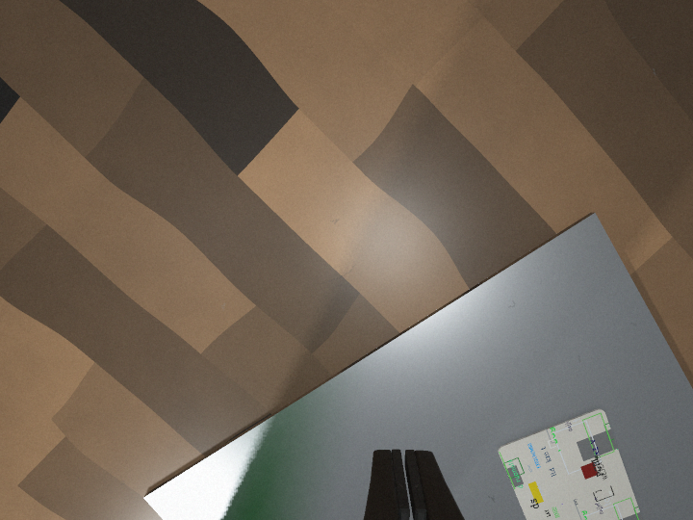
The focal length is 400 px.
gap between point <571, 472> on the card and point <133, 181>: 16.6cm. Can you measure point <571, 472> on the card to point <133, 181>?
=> 16.6cm
